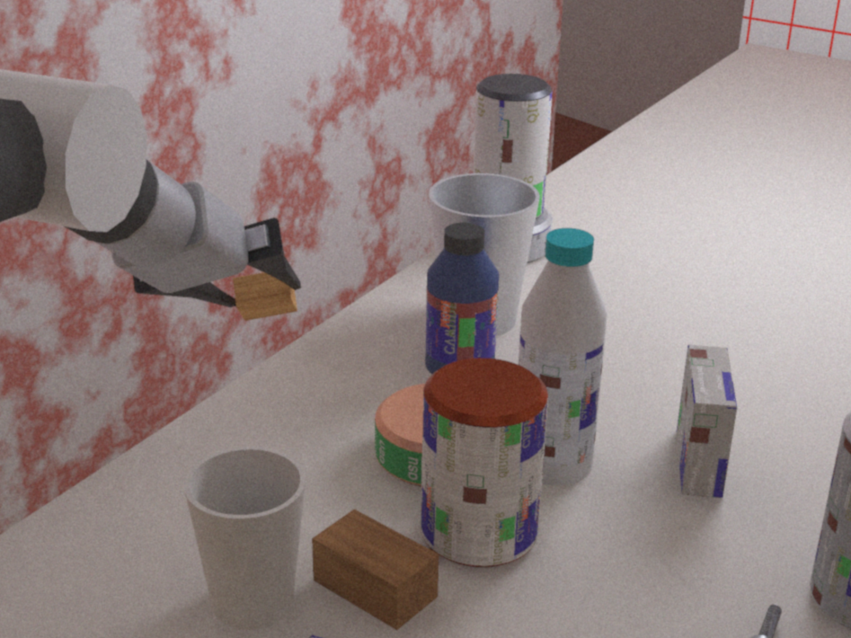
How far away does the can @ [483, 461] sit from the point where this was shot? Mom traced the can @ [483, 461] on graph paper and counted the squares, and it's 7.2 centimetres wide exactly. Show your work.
True size ≈ 7.2 cm (as stated)
Edge pixels: (422, 461), (543, 464)
Size in pixels = √((543 − 422)² + (464 − 461)²) = 121 px
Focal length ≈ 1260 px
Distance = focal length × true size ÷ size in pixels = 1260 × 7.2 ÷ 121 = 75.0 cm
